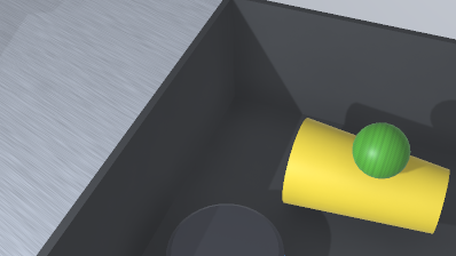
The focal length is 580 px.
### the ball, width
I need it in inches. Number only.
1.5

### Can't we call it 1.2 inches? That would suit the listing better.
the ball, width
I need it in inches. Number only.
1.5

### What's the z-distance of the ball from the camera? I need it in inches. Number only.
15.4

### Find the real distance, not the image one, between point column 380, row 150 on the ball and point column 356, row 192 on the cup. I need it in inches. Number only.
1.9

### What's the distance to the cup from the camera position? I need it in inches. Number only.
16.8

